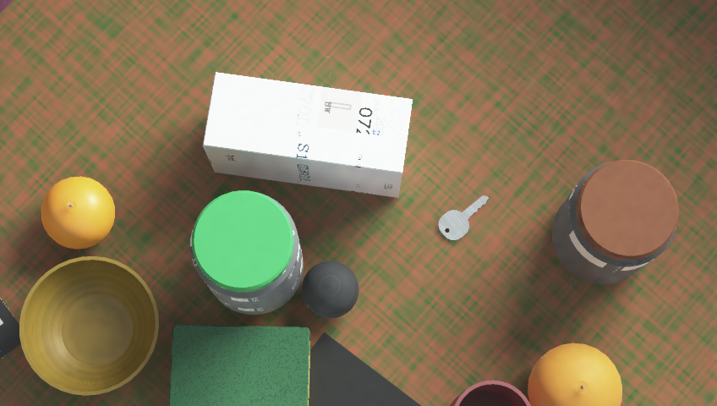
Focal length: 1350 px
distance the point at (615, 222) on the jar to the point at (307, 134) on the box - 25cm.
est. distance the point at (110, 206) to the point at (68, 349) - 13cm.
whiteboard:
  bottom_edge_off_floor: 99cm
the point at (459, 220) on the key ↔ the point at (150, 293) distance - 27cm.
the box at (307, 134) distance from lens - 109cm.
